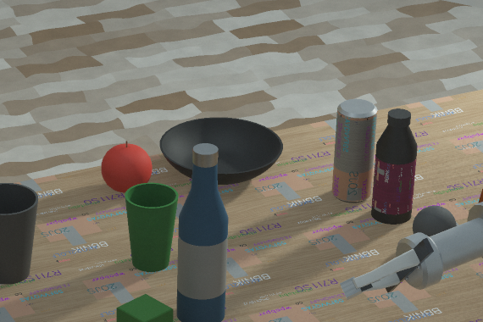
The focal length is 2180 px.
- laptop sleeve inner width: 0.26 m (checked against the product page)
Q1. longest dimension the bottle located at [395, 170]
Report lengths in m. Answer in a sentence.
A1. My estimate is 0.16 m.

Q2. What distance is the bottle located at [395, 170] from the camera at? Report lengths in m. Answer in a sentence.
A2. It's 2.86 m away.

